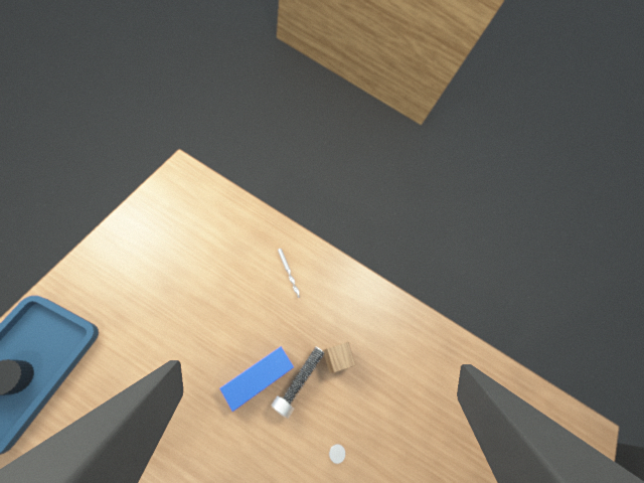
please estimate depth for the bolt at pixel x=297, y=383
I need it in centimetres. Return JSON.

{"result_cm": 38.4}

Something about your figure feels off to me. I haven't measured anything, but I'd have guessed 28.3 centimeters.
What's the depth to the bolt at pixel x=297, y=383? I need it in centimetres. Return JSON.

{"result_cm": 38.4}

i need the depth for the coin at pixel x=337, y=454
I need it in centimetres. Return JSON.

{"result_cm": 37.8}

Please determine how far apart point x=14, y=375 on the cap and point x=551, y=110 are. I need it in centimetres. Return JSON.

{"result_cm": 230.6}

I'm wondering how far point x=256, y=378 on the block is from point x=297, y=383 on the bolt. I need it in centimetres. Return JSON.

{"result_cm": 4.9}

